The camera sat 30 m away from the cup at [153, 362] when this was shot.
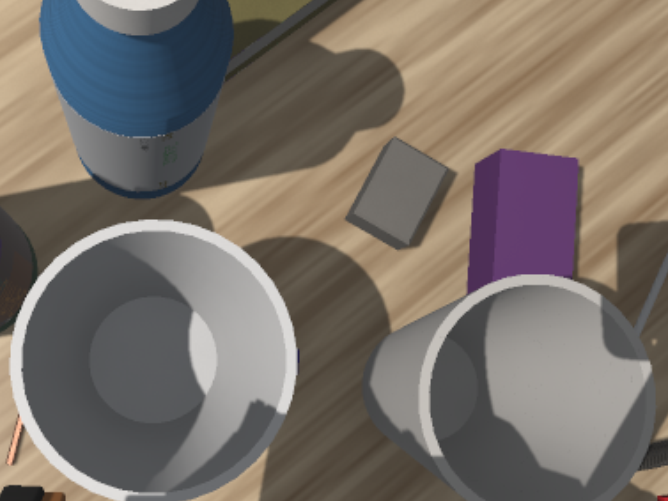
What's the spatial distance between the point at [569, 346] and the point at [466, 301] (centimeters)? 5.4 centimetres
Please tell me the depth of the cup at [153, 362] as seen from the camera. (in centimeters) That 30 m doesn't fit this picture. I'd estimate 29.5 centimetres.
